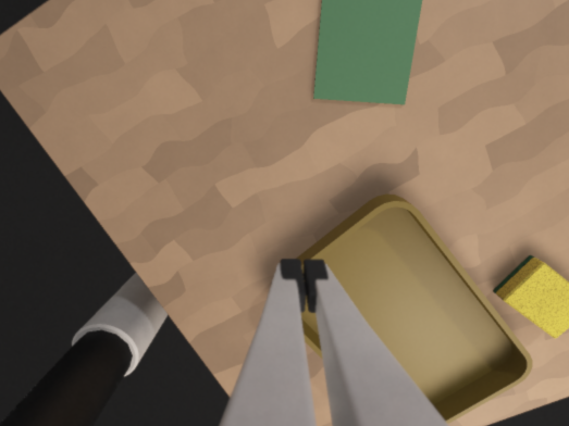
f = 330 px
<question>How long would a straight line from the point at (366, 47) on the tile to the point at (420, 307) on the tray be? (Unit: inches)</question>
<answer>12.6 inches.</answer>
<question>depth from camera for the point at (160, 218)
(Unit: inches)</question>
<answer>16 inches.</answer>
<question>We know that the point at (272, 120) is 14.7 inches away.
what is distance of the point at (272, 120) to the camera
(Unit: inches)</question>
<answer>14.7 inches.</answer>
